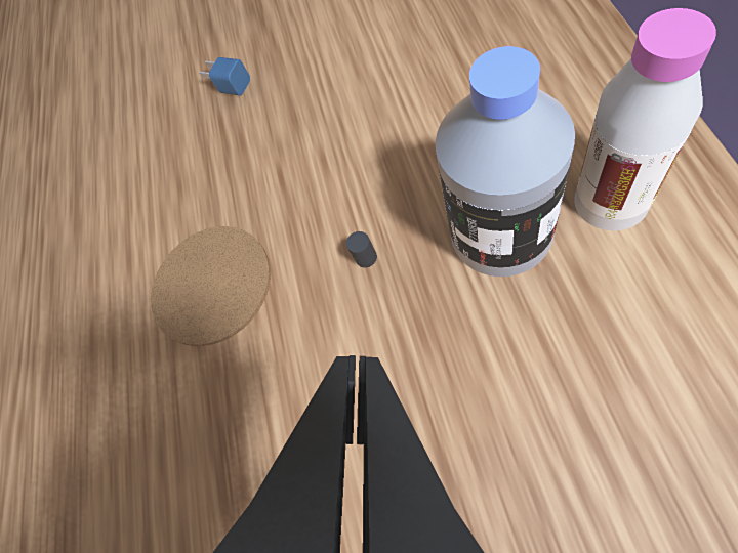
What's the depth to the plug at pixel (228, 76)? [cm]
around 44 cm

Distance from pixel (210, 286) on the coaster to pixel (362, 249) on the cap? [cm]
around 12.7 cm

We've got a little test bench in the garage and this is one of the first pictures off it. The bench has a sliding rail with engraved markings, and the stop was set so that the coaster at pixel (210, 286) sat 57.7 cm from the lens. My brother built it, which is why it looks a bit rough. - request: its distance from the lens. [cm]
57.7 cm

